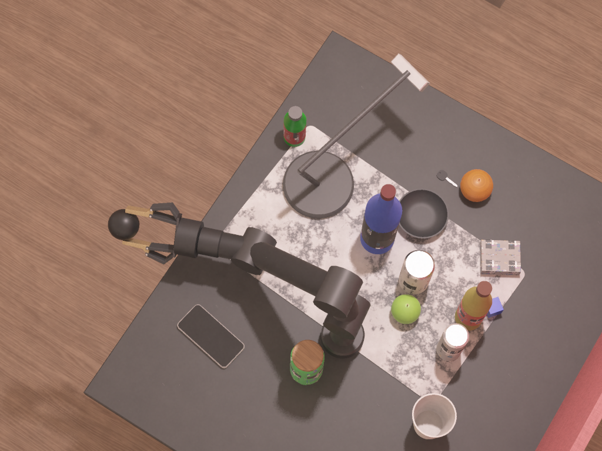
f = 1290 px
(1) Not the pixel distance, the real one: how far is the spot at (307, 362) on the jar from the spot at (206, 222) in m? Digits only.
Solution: 0.43
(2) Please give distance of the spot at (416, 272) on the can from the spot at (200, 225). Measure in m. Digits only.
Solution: 0.46
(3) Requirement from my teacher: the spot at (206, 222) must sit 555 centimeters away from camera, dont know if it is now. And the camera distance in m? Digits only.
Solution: 2.85
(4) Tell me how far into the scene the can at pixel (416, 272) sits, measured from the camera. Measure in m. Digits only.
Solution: 2.69
